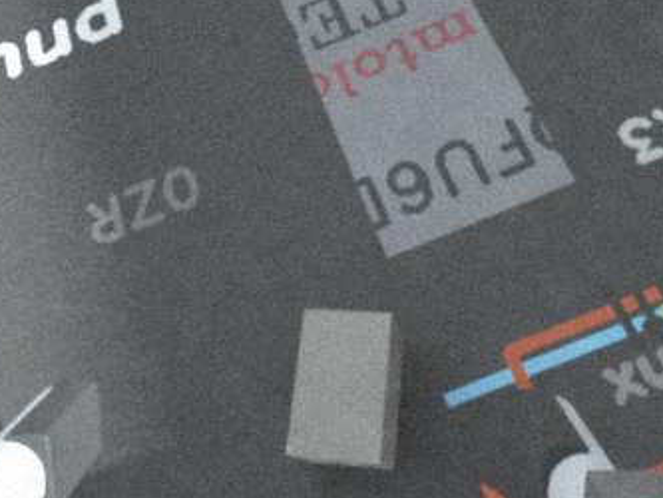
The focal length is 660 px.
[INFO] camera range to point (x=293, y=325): 0.18m
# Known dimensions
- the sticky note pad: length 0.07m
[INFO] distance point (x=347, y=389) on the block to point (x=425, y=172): 0.07m
